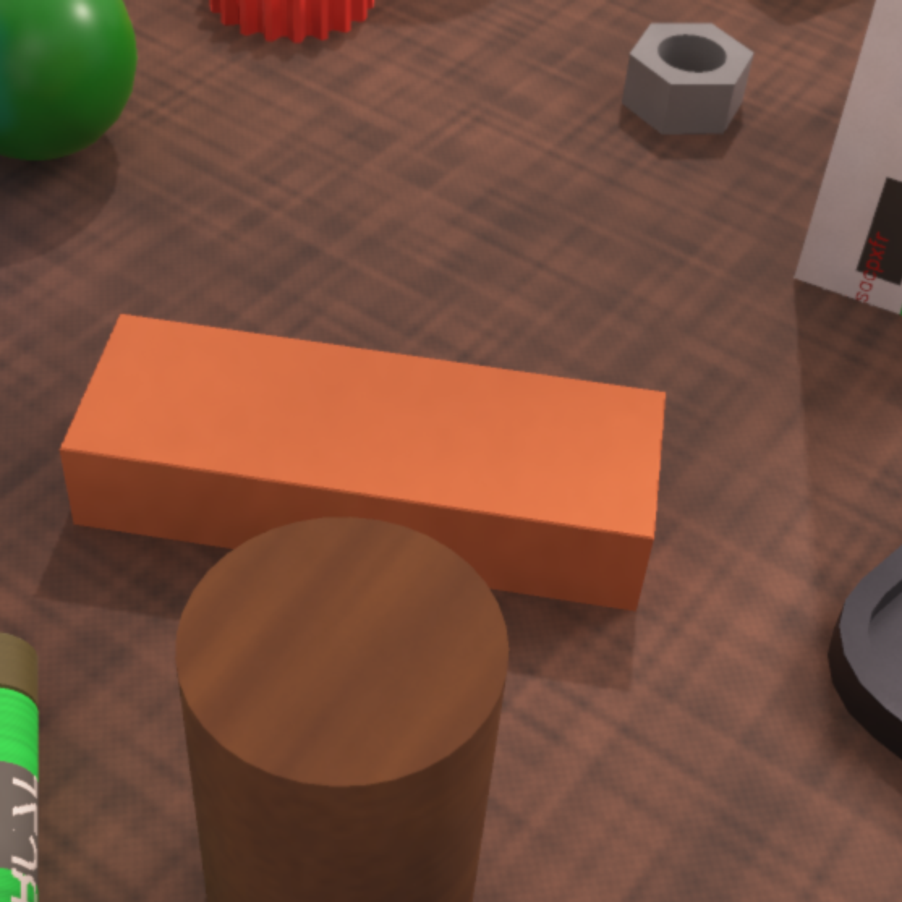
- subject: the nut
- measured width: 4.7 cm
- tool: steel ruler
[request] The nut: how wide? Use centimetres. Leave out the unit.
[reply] 4.7
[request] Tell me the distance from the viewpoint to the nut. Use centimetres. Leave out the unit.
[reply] 58.7
